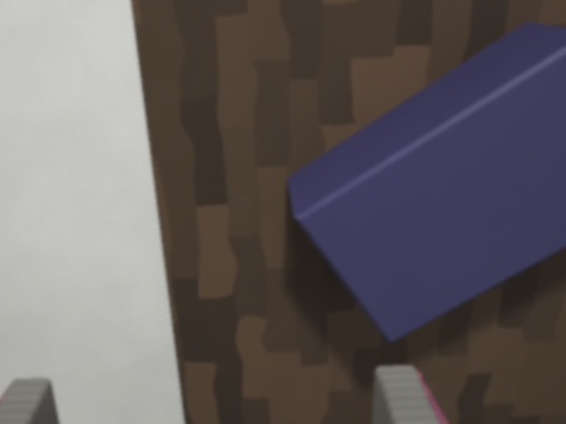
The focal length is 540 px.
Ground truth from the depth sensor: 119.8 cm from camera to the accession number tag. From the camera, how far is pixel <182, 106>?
16.5 cm
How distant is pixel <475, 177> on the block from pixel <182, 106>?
8.8 cm
